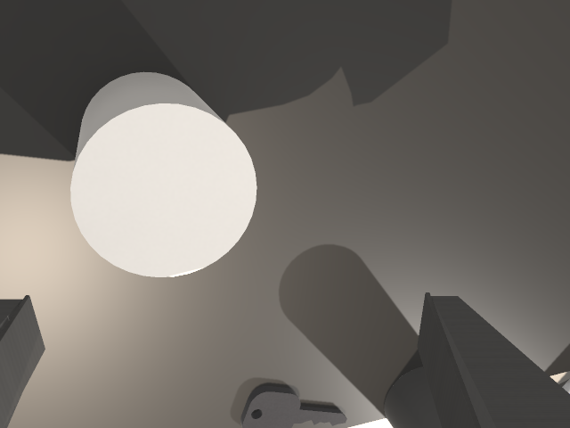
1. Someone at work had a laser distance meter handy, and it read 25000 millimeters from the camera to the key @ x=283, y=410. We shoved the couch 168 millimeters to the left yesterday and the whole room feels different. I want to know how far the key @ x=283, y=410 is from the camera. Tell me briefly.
I think there's been a mix-up: it looks like 190 millimeters, not 25000 millimeters.
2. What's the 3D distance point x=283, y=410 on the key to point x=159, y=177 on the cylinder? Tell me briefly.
About 117 millimeters apart.
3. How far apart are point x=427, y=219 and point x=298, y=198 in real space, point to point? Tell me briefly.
That's roughly 47 millimeters.
